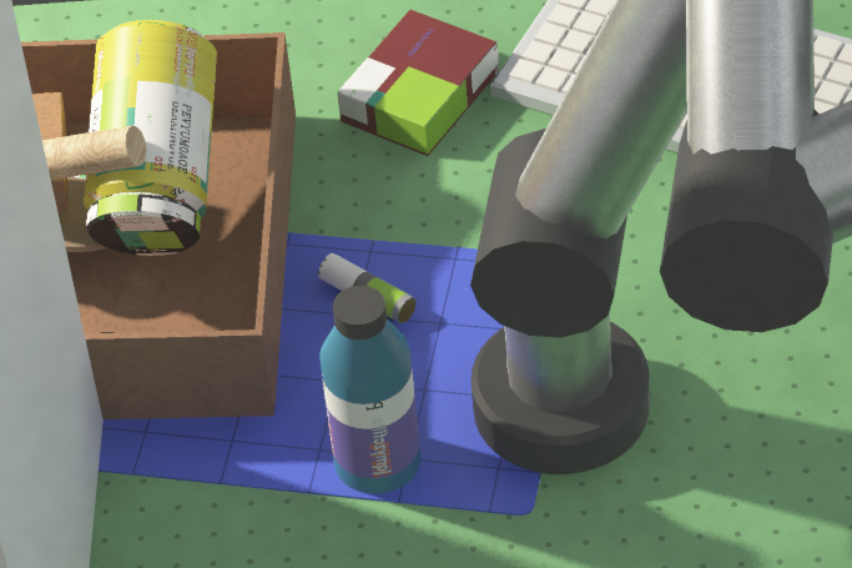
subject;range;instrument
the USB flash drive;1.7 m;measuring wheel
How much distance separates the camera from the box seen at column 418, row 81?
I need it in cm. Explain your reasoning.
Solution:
True size ≈ 9.5 cm
Edges: (374, 134), (462, 29)
Size in the image = sqrt((462 - 374)^2 + (134 - 29)^2) = 137 px
Focal length ≈ 3210 px
Distance = focal length * true size / size in the image = 3210 * 9.5 / 137 = 222.6 cm
